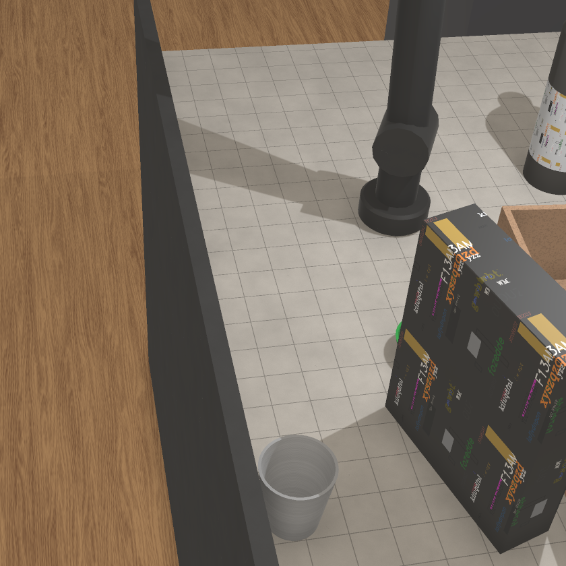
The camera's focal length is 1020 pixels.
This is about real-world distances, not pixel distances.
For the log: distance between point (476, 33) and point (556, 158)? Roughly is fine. approximately 124cm
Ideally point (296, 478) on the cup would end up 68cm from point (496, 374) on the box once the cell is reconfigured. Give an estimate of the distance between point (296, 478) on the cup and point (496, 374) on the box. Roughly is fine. approximately 24cm
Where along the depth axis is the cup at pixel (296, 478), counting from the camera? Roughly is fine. approximately 103cm
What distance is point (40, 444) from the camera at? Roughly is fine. approximately 200cm
